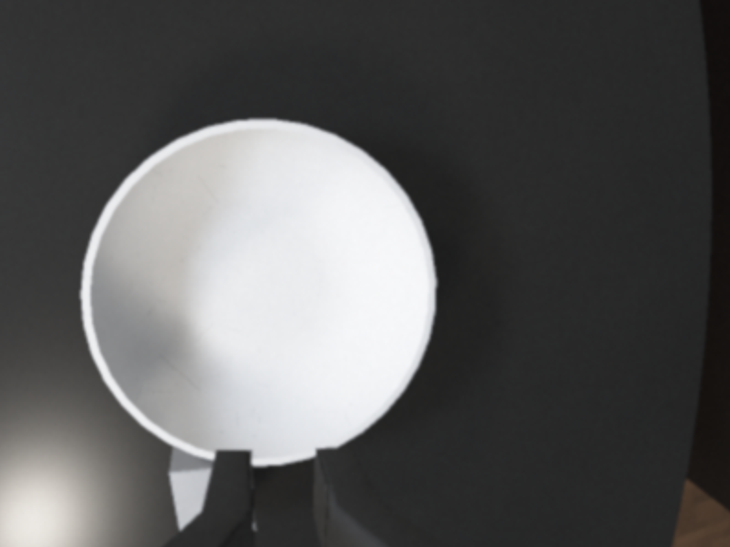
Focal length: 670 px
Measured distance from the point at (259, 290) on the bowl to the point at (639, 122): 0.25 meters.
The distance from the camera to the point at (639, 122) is 0.382 meters.
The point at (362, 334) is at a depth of 0.353 meters.
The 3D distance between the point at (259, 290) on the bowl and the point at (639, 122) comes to 0.25 meters.
